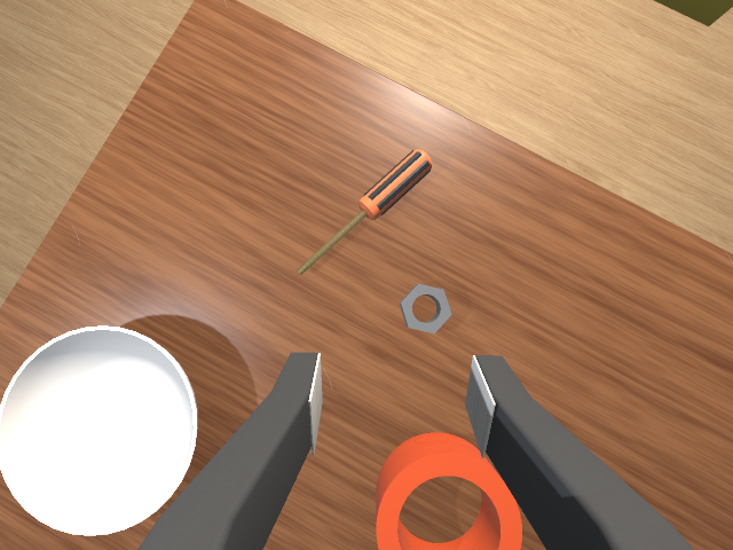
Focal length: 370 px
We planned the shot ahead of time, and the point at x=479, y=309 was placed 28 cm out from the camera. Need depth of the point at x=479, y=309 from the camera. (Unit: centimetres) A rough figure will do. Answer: 28
